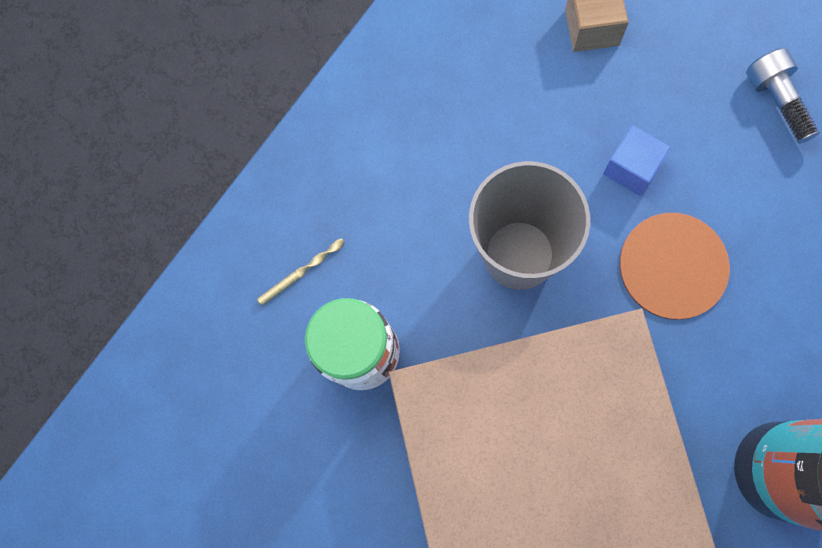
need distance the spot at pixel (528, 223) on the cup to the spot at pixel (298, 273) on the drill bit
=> Approximately 0.198 m.
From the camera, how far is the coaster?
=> Approximately 0.646 m.
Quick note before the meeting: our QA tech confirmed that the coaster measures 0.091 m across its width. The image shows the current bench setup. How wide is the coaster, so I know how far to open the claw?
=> 0.091 m.
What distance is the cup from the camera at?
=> Approximately 0.651 m.
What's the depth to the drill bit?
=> Approximately 0.642 m.
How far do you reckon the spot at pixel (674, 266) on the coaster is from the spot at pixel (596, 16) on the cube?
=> Approximately 0.222 m.
